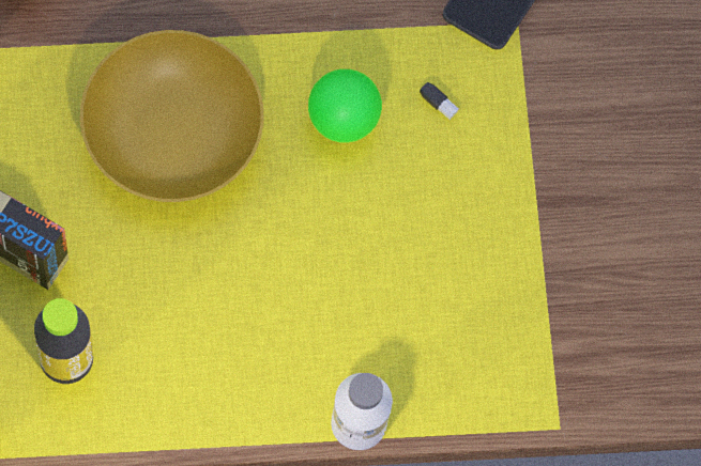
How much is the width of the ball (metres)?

roughly 0.07m

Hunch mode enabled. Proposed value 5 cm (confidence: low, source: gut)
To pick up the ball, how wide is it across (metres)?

roughly 0.07m

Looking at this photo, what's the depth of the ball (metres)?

roughly 2.61m

